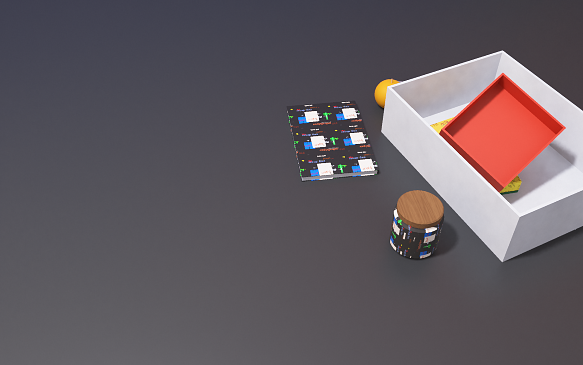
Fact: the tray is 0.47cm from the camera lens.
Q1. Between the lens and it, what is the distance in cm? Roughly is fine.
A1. Roughly 123cm. The 0.47cm figure must have the wrong number or unit.

